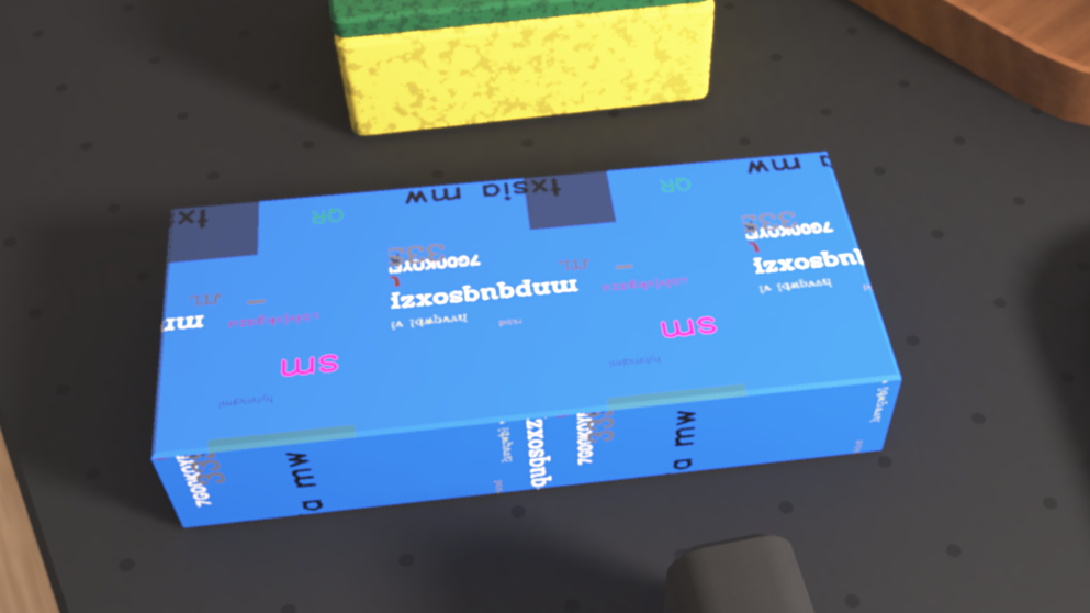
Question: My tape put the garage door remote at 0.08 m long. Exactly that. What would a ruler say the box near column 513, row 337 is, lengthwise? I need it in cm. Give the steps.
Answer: Distance from the camera ≈ 27.5 cm
Edge pixels: (158, 370), (872, 291)
Size in pixels = √((872 − 158)² + (370 − 291)²) = 718 px
Focal length ≈ 1360 px
Actual size = distance from the camera × size in pixels ÷ focal length = 27.5 × 718 ÷ 1360 = 14.5 cm
